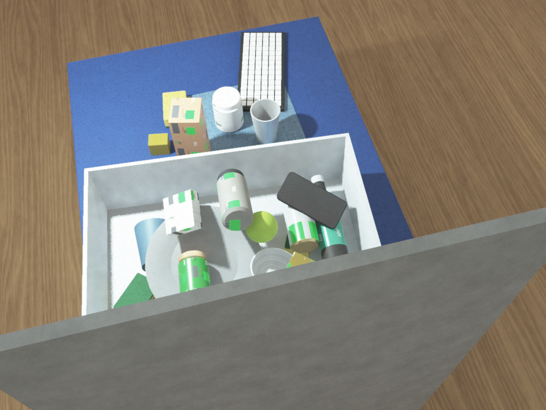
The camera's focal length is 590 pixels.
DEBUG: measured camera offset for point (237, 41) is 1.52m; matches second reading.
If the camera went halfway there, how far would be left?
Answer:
0.76m
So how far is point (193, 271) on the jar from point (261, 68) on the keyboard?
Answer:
roughly 0.61m
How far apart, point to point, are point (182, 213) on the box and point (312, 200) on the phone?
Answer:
roughly 0.25m
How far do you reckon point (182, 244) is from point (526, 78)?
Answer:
roughly 1.75m
